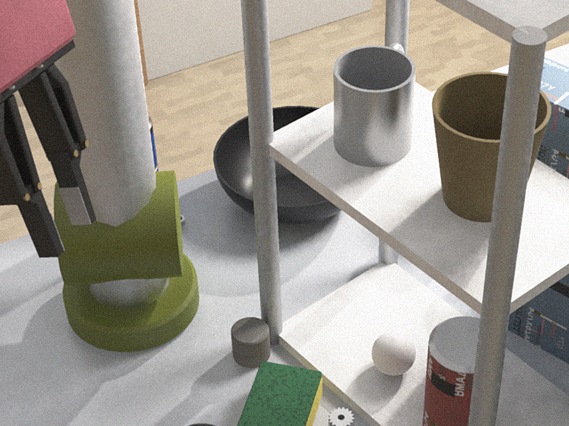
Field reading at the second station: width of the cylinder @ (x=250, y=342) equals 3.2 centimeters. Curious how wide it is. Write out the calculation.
True size = 3.2 cm (given)
Answer: 3.2 cm
